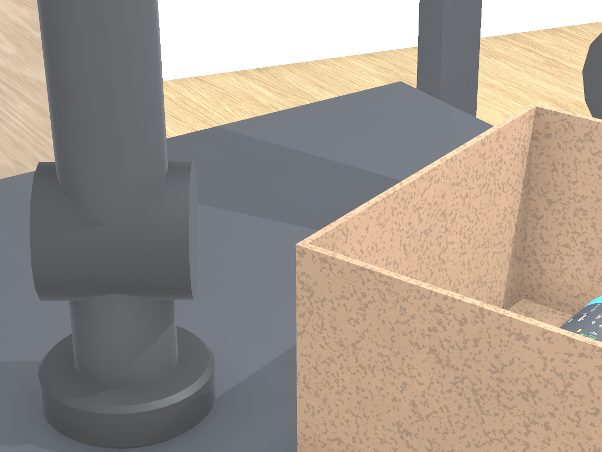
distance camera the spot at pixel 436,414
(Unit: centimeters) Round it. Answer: Approx. 88 cm.
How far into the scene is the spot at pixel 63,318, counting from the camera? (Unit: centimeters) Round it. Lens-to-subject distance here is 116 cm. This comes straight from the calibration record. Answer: 116 cm.
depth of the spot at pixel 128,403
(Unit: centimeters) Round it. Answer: Approx. 99 cm.
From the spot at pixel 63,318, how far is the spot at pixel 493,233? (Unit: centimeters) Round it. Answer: Approx. 35 cm.
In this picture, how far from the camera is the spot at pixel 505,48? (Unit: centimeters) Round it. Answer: Approx. 375 cm.
